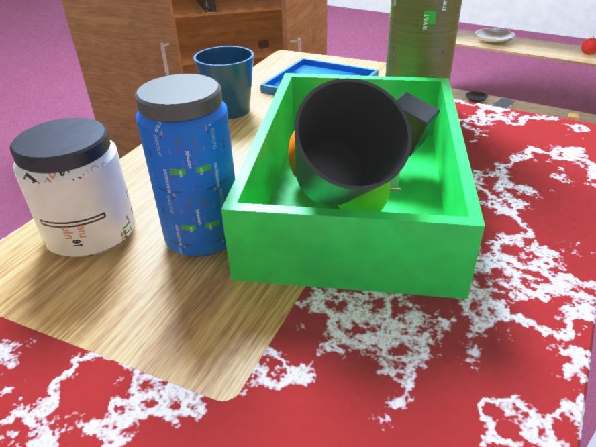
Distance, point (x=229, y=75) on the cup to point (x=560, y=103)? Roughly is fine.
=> Approx. 2.21 meters
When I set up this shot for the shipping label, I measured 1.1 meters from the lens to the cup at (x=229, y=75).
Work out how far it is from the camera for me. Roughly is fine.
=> 1.1 meters
